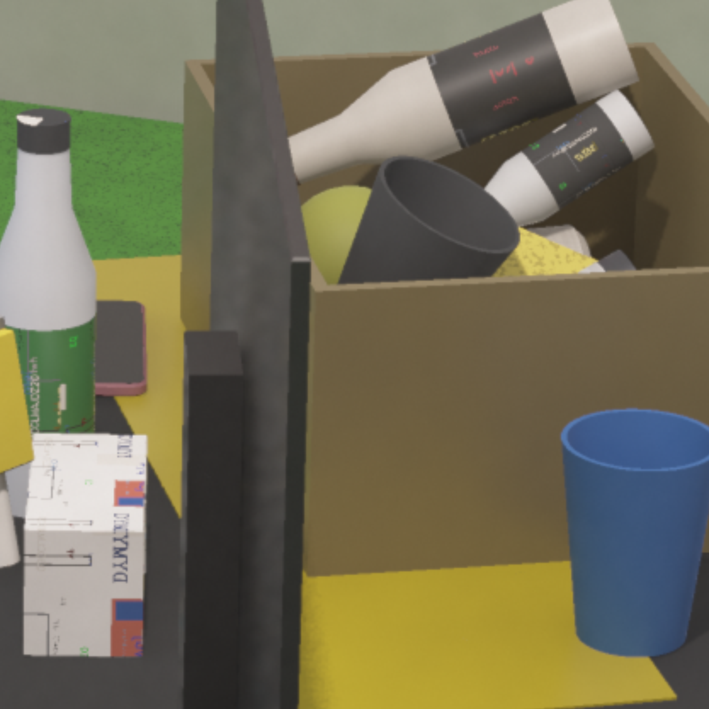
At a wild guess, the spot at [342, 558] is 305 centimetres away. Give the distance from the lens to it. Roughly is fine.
273 centimetres
